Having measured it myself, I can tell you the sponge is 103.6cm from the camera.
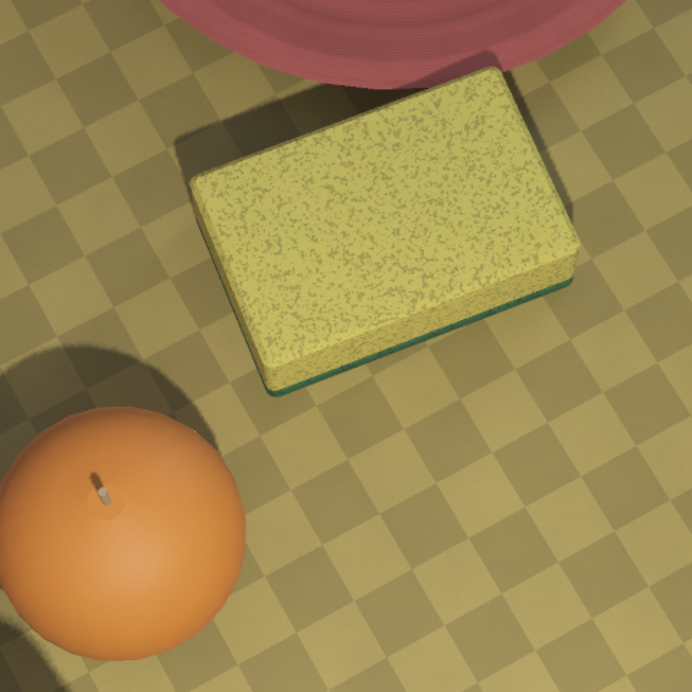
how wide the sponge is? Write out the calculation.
Depth ~ 103.6 cm (given)
Edges: (345, 120), (429, 338)
Size in the image = sqrt((429 - 345)**2 + (338 - 120)**2) = 234 px
Focal length ~ 2410 px
Physical size = depth * size in the image / focal length = 103.6 * 234 / 2410 = 10.1 cm
